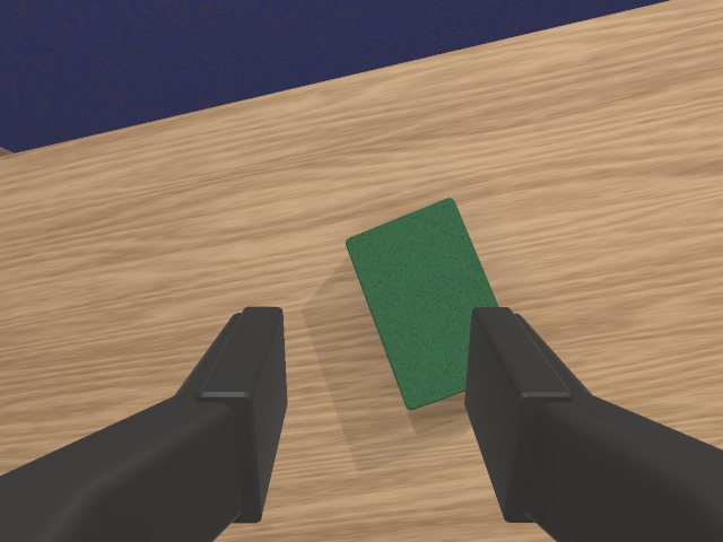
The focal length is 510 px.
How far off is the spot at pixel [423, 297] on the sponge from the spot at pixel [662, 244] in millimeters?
156 millimetres
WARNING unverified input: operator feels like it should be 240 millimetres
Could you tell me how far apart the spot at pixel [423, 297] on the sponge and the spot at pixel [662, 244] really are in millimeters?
156 millimetres
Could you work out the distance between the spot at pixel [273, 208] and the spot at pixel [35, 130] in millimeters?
925 millimetres
